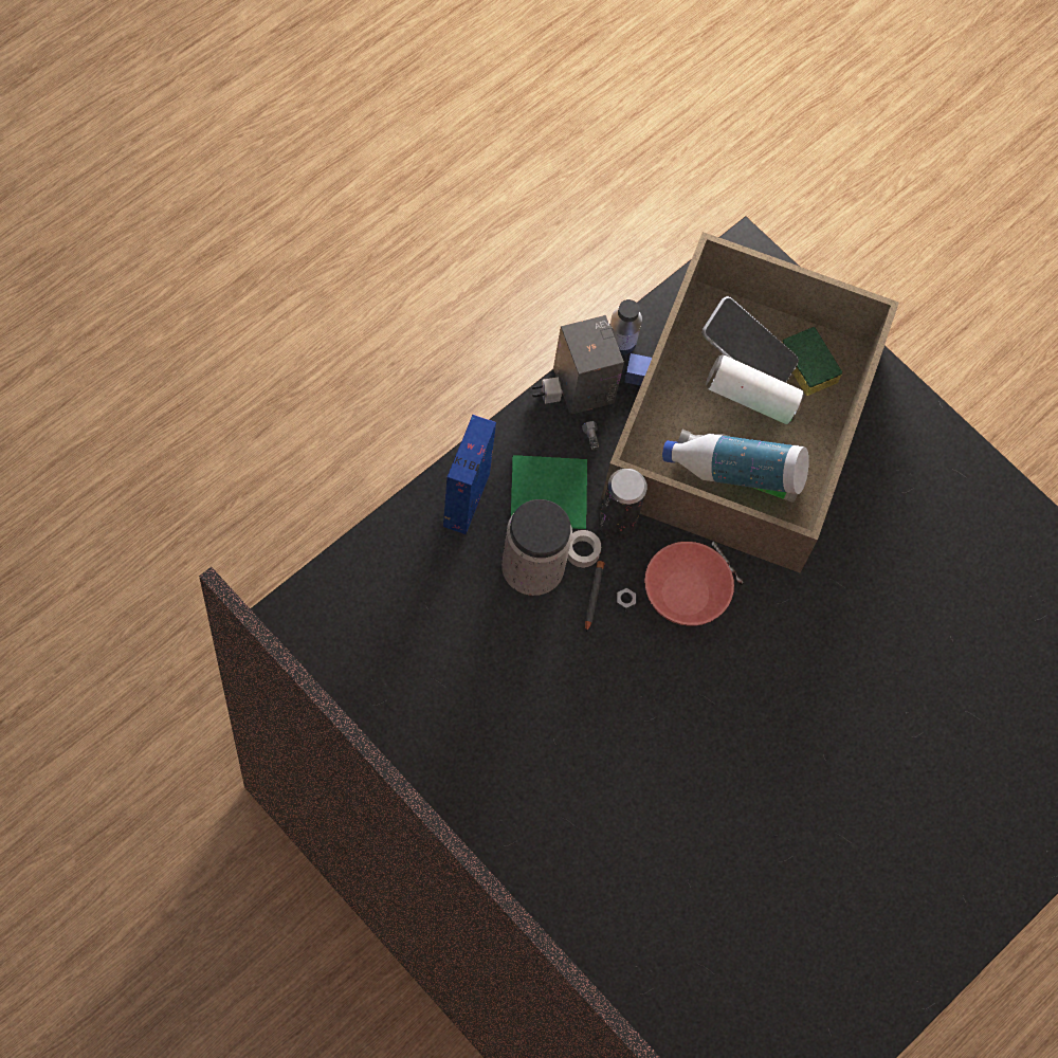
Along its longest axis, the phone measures 0.15 m.
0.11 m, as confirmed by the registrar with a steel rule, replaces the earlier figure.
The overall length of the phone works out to 0.11 m.
